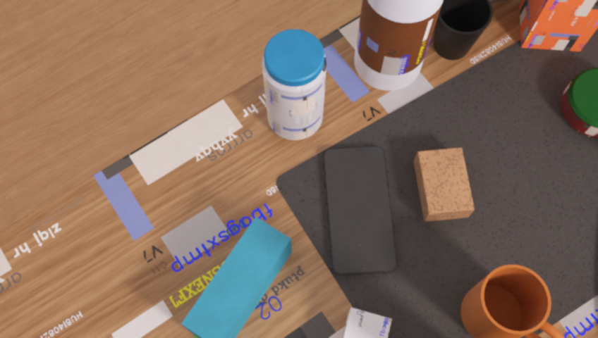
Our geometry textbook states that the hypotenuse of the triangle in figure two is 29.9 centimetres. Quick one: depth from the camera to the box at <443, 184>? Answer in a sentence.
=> The box at <443, 184> is at a depth of 79.4 centimetres.
